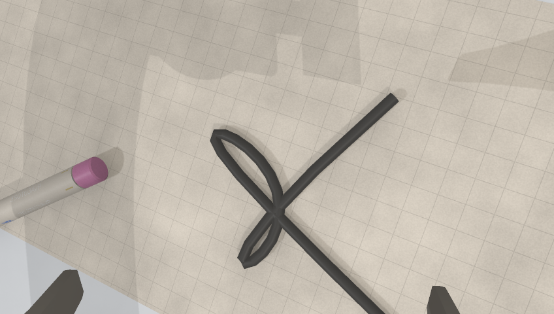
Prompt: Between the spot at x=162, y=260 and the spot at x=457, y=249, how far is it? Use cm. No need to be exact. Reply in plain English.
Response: Somewhere around 17 cm.

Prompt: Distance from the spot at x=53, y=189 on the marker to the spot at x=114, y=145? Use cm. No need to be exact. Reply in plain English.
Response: Around 5 cm, point to point.

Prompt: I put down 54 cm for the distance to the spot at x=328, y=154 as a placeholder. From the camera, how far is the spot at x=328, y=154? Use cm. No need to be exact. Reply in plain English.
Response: 22 cm or so.

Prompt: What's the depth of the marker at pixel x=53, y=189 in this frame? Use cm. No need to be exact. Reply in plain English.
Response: Close to 26 cm.

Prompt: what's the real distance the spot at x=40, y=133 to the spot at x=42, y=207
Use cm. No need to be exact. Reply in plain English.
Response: It's about 5 cm.

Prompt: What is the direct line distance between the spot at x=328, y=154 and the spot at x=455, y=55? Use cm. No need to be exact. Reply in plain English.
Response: They're about 8 cm apart.

